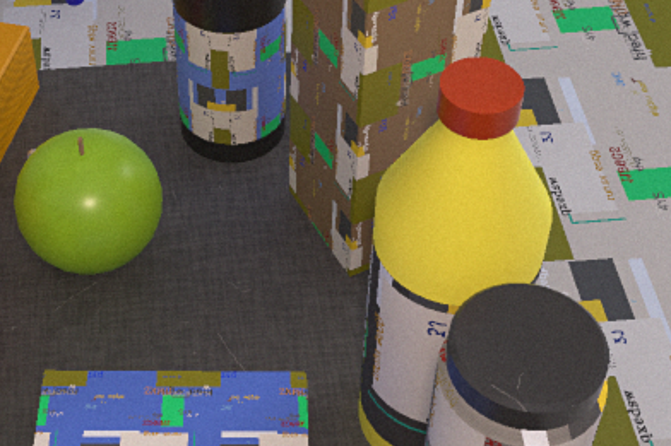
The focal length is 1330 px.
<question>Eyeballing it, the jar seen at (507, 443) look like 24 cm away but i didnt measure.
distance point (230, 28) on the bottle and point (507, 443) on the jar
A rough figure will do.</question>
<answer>~28 cm</answer>
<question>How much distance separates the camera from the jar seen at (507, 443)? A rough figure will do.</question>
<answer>~48 cm</answer>
